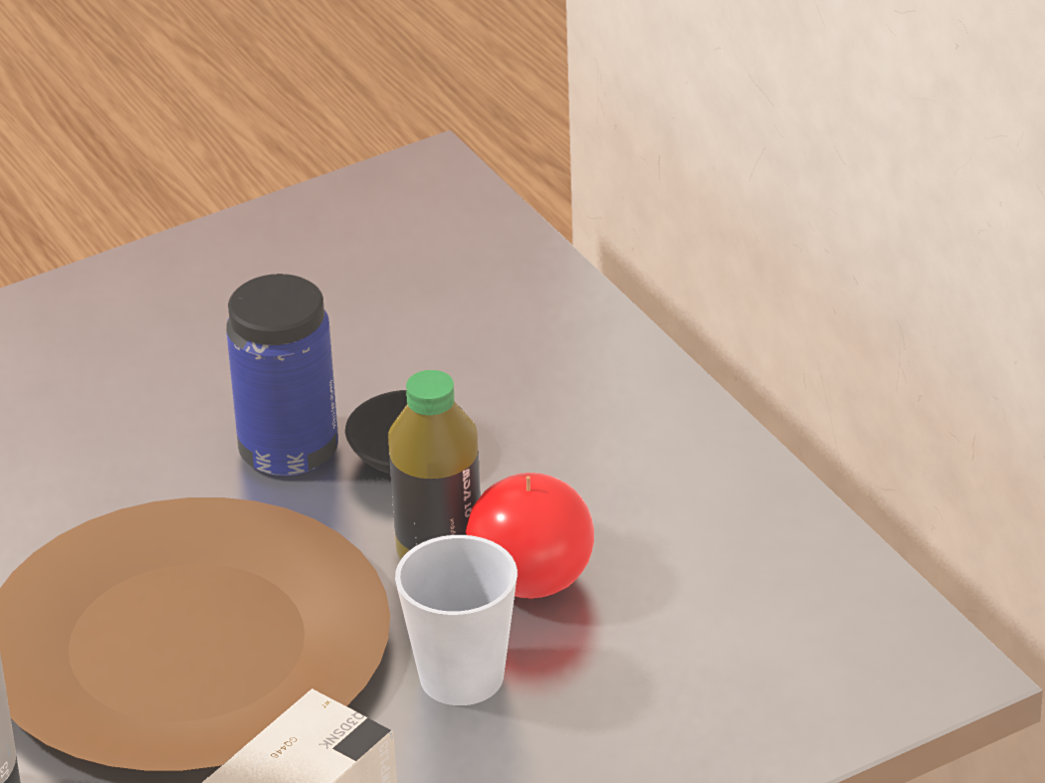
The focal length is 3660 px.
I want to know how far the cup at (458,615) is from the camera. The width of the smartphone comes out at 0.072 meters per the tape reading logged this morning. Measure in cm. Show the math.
Physical span ≈ 6.4 cm
Edge pixels: (405, 620), (511, 620)
Apparent span = 511 − 405 = 106 px
Depth = focal length × physical span ÷ apparent span = 3660 × 6.4 ÷ 106 = 221.0 cm
